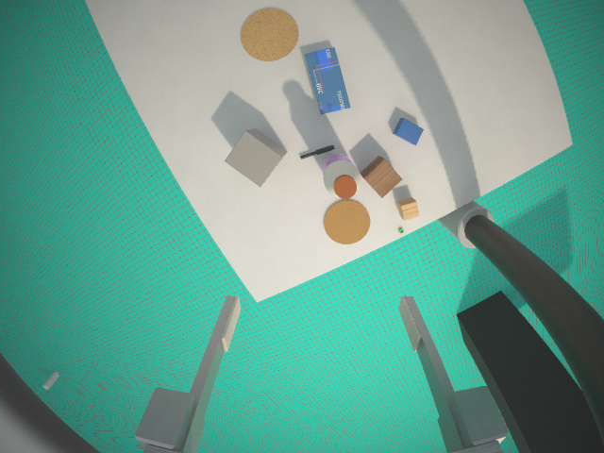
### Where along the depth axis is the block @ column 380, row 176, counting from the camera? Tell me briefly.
Estimated at 48.6 cm.

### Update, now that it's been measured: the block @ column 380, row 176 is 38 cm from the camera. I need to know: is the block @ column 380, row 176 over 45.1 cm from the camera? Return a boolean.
false

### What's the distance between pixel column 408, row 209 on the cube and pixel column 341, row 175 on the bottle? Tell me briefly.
14.9 cm

